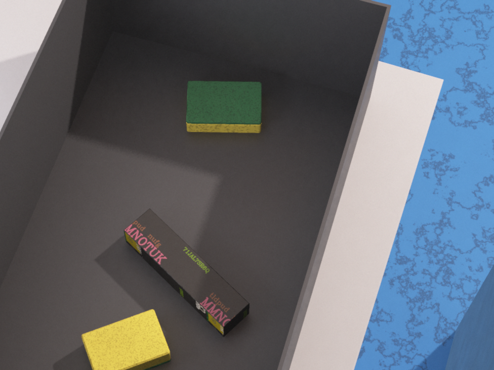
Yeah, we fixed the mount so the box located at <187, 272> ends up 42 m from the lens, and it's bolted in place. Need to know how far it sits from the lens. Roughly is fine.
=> I think there's been a mix-up: it looks like 1.4 m, not 42 m.
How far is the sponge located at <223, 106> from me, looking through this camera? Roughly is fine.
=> It's roughly 1.5 m from the lens.
